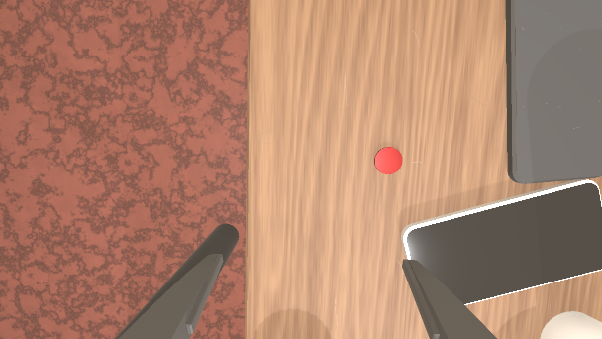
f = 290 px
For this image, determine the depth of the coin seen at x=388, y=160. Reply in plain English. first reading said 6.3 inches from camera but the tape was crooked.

The range from the camera to the coin seen at x=388, y=160 is 8.5 inches.

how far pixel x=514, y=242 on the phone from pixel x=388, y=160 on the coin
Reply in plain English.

Between pixel x=514, y=242 on the phone and pixel x=388, y=160 on the coin, the distance is 4.4 inches.

